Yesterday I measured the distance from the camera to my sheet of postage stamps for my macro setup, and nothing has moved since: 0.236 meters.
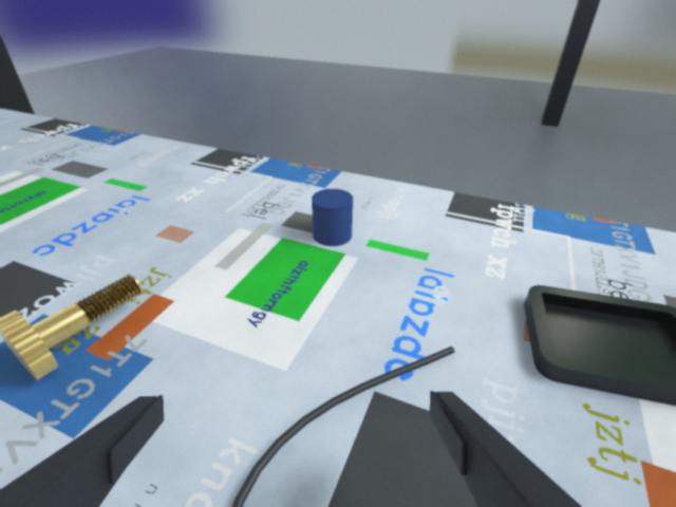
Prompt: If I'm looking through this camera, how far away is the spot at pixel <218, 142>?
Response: ~2.461 meters

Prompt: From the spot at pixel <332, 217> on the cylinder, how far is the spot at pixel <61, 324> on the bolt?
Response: ~0.188 meters

